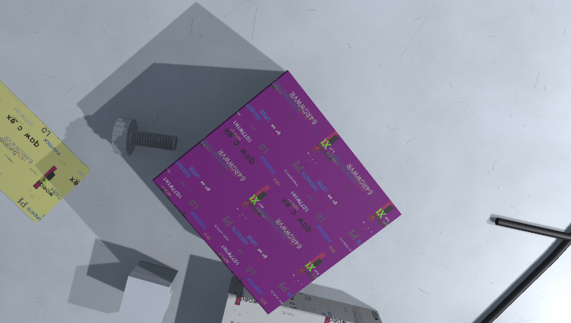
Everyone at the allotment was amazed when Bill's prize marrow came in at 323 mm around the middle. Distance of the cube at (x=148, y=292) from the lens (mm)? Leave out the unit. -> 306
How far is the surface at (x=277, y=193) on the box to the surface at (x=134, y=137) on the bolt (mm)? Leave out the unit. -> 102
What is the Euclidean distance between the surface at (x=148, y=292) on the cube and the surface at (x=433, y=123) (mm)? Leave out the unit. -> 215
